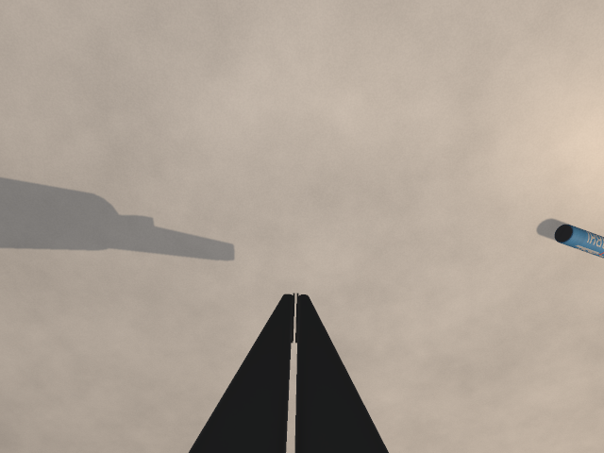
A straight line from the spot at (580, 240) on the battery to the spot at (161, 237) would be 22 cm long.
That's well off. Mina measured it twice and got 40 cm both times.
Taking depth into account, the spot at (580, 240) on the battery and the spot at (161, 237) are 40 cm apart.
